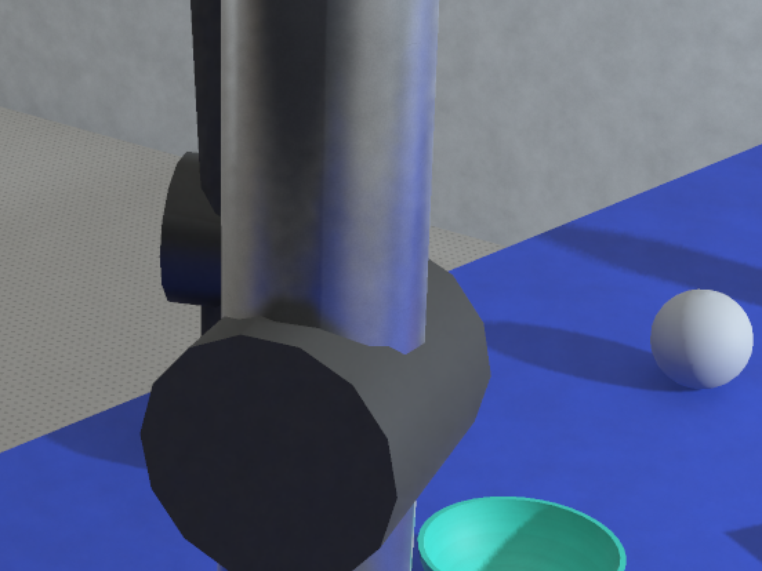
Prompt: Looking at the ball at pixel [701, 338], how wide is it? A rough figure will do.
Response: Probably around 0.06 metres.

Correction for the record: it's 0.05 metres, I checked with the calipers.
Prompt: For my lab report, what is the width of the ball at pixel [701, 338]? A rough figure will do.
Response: 0.05 metres wide.

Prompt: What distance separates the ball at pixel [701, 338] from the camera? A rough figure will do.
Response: 0.94 metres from the camera.

